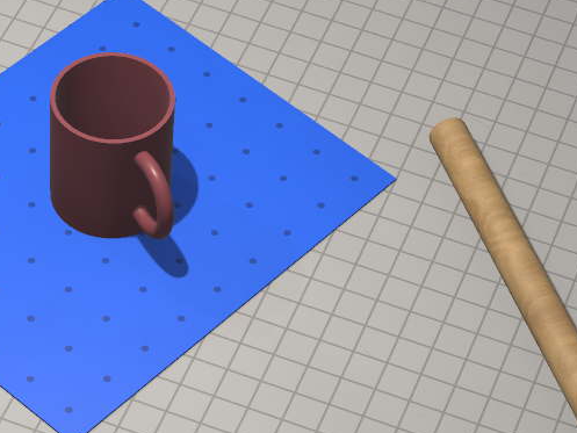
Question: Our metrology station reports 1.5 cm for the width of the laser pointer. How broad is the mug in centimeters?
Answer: roughly 7 cm

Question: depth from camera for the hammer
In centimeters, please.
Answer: roughly 151 cm

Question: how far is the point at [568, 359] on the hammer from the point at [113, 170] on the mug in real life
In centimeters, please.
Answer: roughly 29 cm

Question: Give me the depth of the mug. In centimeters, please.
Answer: roughly 153 cm

